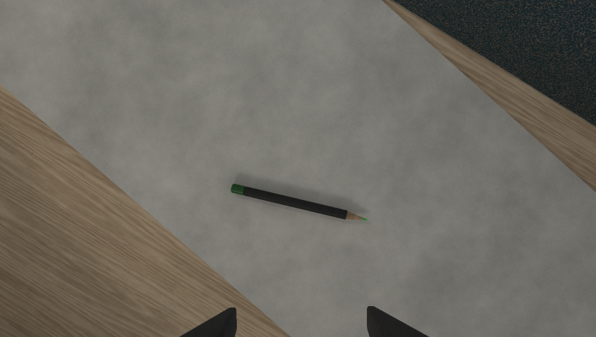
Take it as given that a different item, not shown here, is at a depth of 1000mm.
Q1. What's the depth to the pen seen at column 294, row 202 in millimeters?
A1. 332mm

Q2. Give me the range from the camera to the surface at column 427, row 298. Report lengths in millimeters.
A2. 342mm

